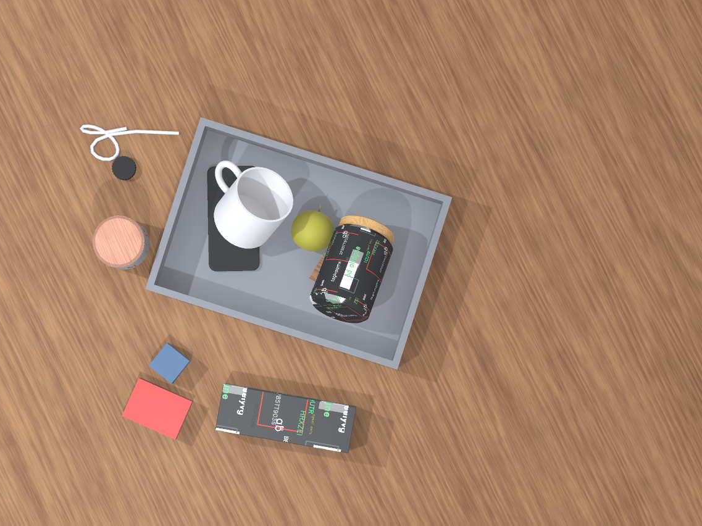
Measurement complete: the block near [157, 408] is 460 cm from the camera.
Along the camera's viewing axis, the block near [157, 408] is 460 cm out.
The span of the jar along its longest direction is 20 cm.
